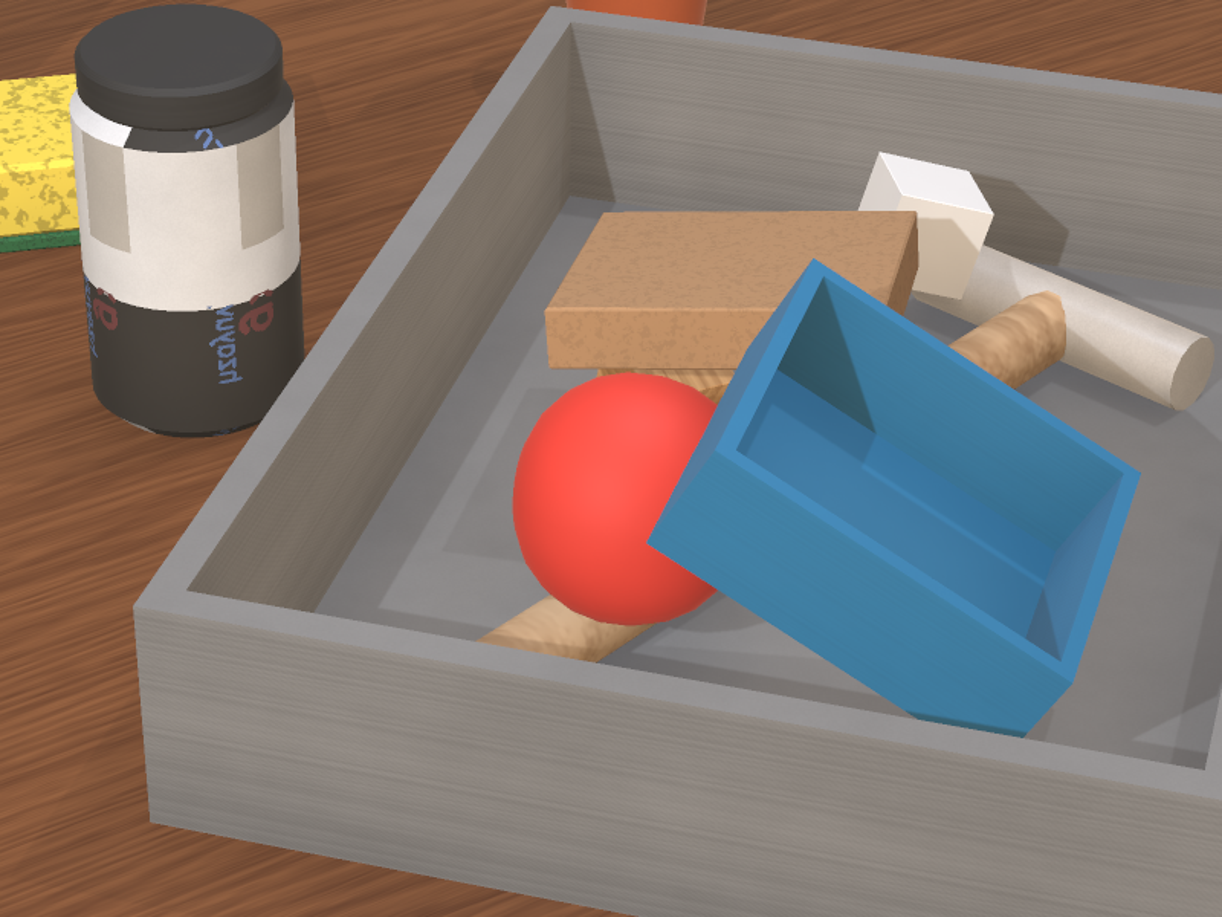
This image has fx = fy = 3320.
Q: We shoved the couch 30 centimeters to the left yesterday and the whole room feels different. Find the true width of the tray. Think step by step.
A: Depth ≈ 91.4 cm
Opposite edges: (723, 396), (1089, 633)
Size in the image = sqrt((1089 - 723)^2 + (633 - 396)^2) = 436 px
Physical size = depth * size in the image / focal length = 91.4 * 436 / 3320 = 12.0 cm
